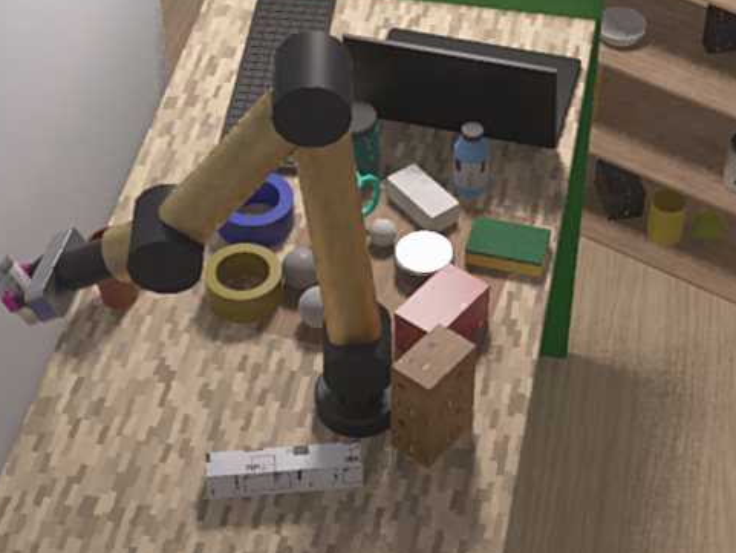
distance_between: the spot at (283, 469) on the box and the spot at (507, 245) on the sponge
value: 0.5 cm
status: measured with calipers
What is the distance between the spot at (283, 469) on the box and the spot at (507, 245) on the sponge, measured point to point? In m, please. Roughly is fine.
That 0.5 cm doesn't fit this picture. I'd estimate 0.5 meters.

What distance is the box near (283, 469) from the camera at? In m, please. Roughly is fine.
2.2 meters

